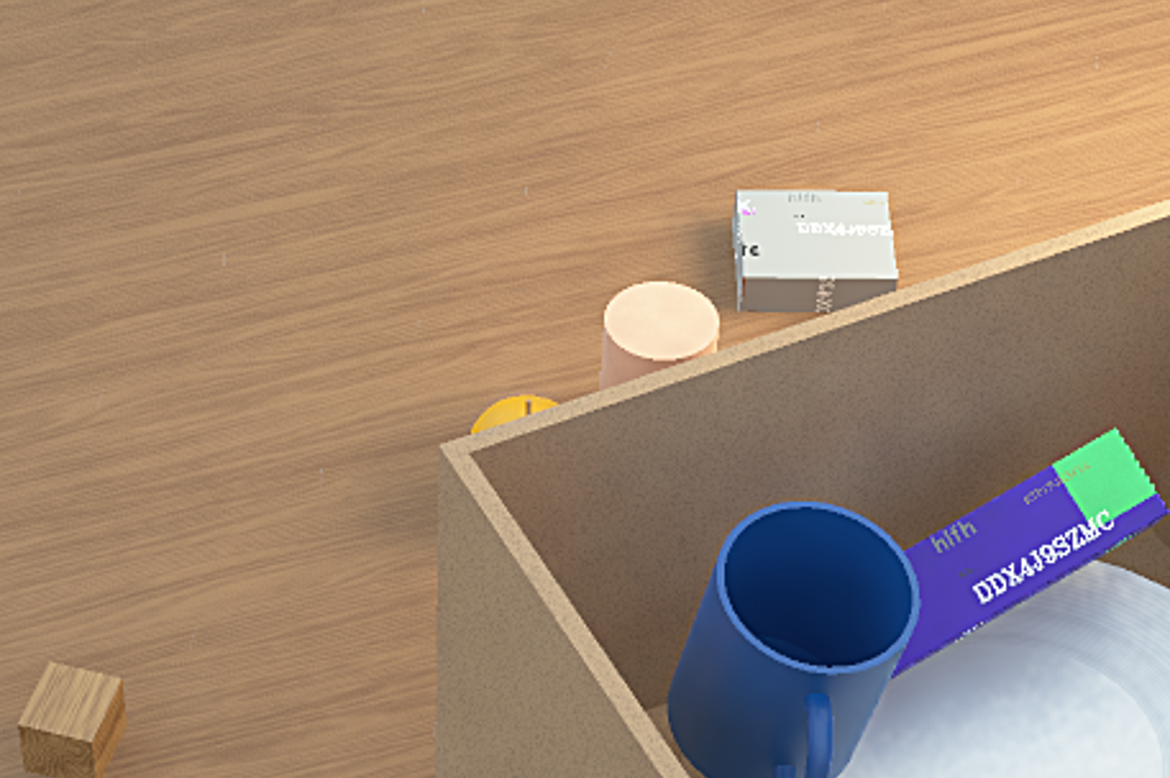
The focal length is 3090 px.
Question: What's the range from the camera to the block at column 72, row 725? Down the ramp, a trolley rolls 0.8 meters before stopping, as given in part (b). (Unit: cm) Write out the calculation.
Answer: True span ≈ 4.7 cm
Endpoints: (24, 712), (121, 736)
Apparent span = √((121 - 24)² + (736 - 712)²) = 100 px
Depth = focal length · true span / apparent span = 3090 · 4.7 / 100 = 145.2 cm
